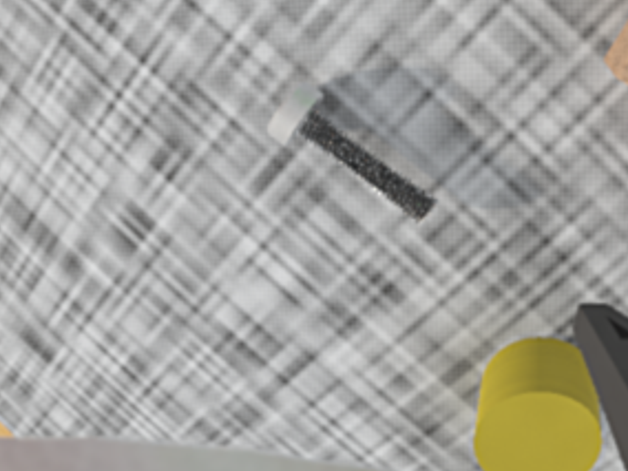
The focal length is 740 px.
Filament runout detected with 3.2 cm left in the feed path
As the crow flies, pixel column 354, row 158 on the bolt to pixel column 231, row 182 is 4.8 cm.
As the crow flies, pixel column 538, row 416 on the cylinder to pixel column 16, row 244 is 20.2 cm.
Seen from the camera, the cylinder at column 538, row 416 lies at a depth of 20.5 cm.
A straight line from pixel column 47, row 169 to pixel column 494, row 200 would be 15.8 cm long.
